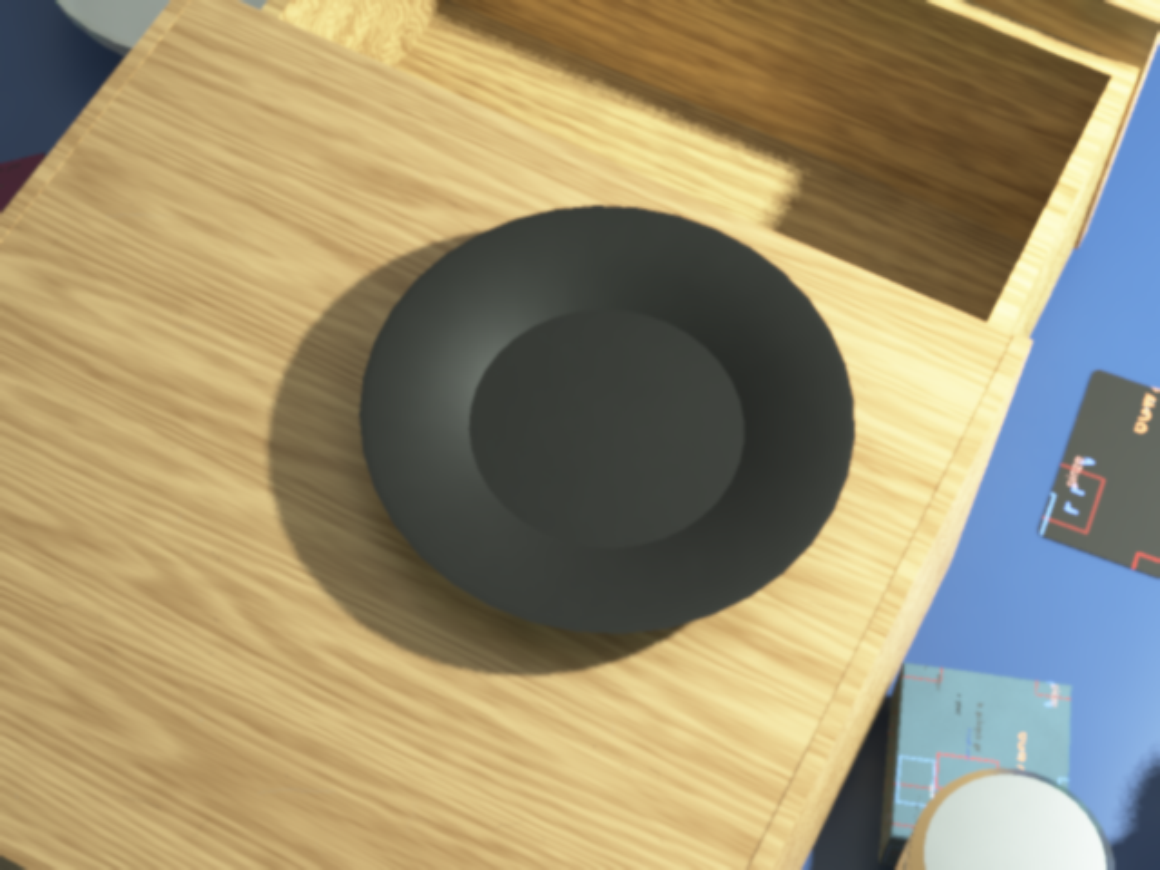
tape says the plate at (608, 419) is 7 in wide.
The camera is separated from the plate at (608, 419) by 33 in.
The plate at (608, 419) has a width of 7 in.
